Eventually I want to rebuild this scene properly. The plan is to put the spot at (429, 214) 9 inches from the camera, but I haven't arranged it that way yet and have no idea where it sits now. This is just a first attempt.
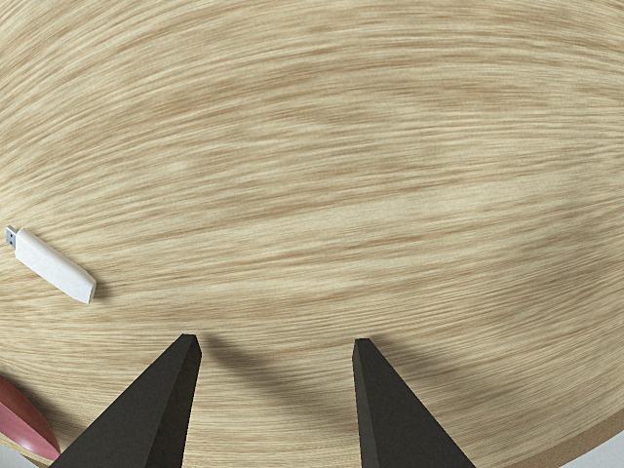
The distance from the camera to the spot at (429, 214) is 3 inches.
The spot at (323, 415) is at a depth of 5 inches.
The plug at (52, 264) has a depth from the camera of 3 inches.
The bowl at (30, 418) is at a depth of 5 inches.
